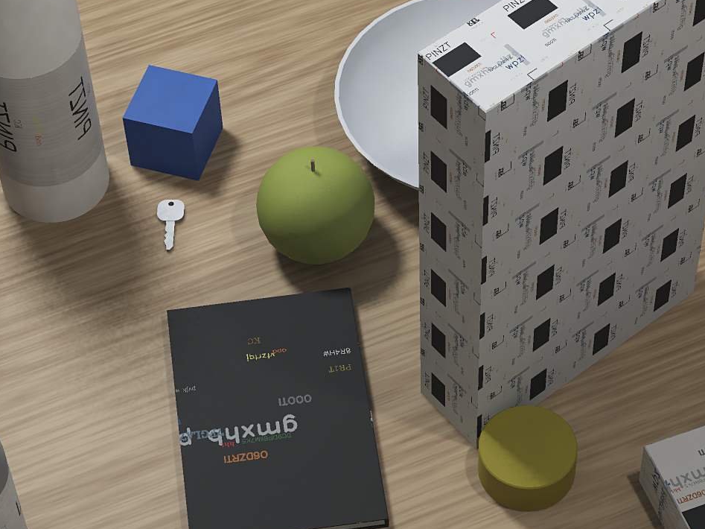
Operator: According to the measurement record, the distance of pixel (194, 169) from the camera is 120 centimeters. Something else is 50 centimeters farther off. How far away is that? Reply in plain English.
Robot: That would be 170 centimeters.
